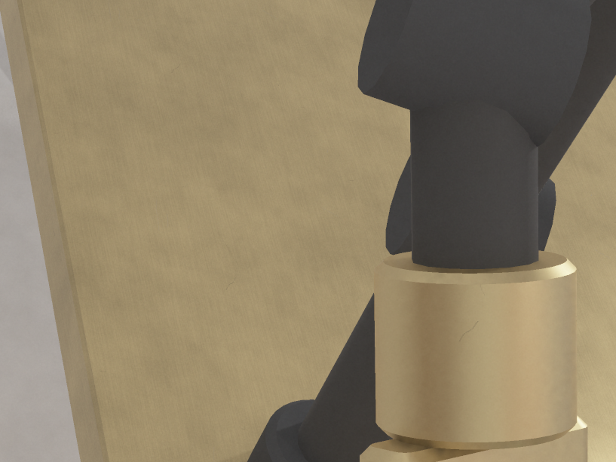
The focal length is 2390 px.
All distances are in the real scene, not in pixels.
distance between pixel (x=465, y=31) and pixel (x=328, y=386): 39.5 centimeters
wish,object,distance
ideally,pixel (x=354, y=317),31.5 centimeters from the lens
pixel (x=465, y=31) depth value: 73.4 centimeters
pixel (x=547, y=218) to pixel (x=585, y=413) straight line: 28.3 centimeters
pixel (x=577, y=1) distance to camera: 75.3 centimeters
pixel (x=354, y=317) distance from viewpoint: 126.8 centimeters
